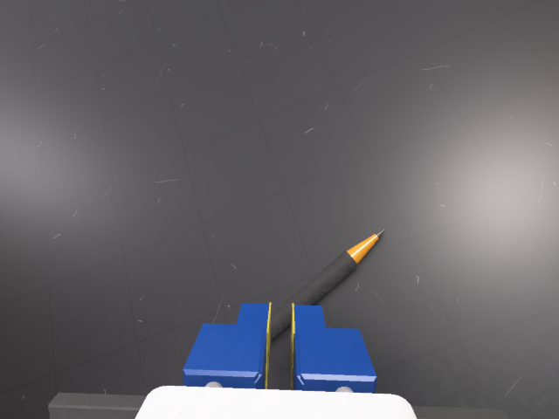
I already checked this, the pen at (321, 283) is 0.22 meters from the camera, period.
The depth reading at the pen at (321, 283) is 0.22 meters.
